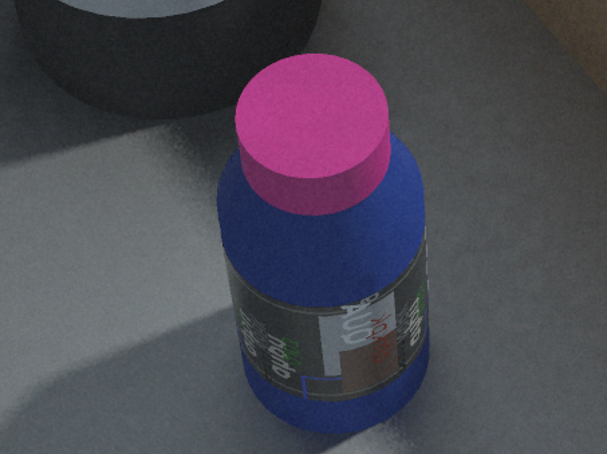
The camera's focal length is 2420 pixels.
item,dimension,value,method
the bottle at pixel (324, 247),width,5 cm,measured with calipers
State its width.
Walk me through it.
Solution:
Actual size ≈ 5.0 cm, as given
Answer: 5.0 cm
